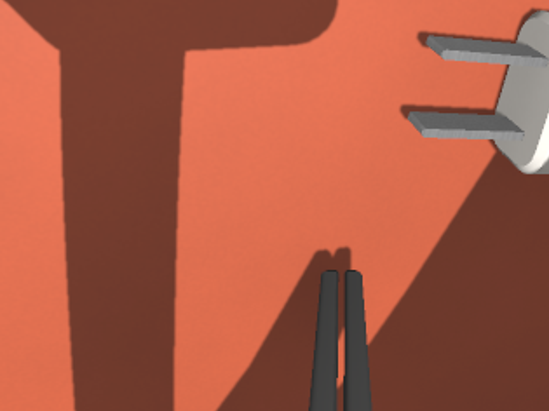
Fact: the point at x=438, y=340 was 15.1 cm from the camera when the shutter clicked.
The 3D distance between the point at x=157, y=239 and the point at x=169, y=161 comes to 1.5 cm.
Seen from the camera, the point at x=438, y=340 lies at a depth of 15.1 cm.
